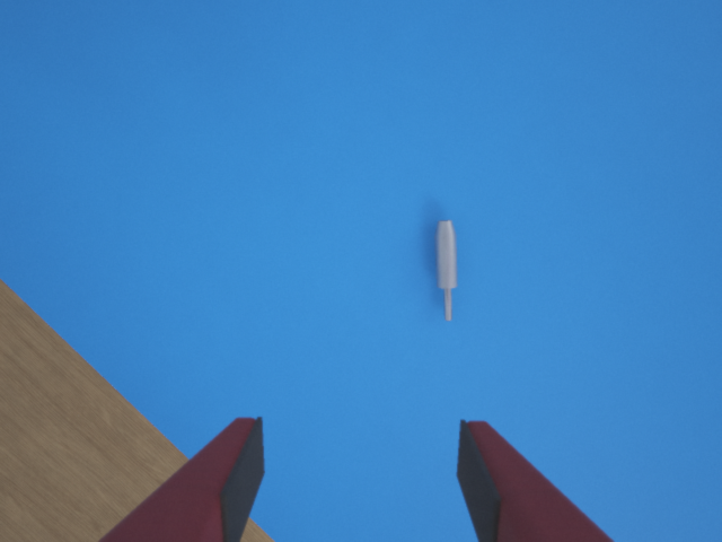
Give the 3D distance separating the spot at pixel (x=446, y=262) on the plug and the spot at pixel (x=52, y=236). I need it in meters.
about 0.195 m
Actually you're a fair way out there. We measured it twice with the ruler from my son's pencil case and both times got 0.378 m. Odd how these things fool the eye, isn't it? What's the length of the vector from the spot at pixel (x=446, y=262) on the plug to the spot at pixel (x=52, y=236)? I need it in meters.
0.378 m
